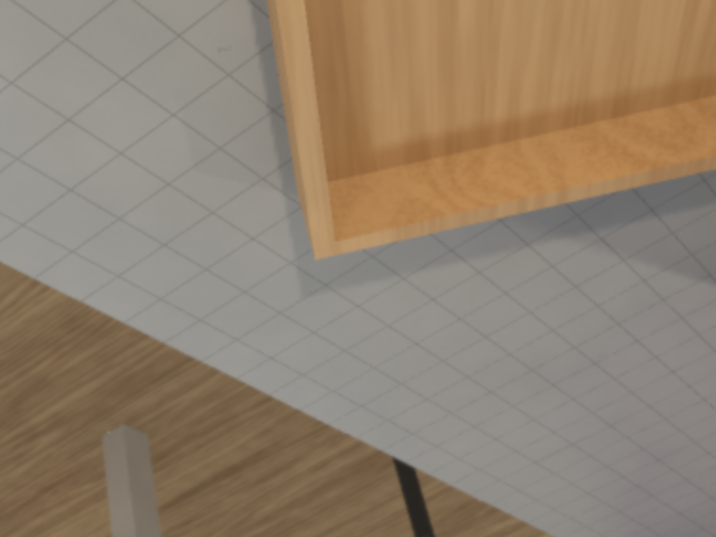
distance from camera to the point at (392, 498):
2890 mm.
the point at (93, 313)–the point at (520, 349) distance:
1571 mm.
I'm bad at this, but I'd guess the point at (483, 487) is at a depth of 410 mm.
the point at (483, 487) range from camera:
624 mm.
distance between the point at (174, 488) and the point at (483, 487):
2053 mm.
